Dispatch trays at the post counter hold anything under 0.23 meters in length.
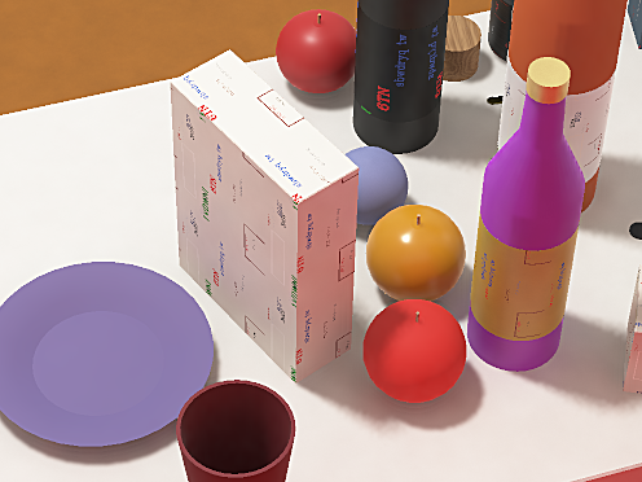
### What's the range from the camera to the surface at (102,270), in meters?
1.78 meters

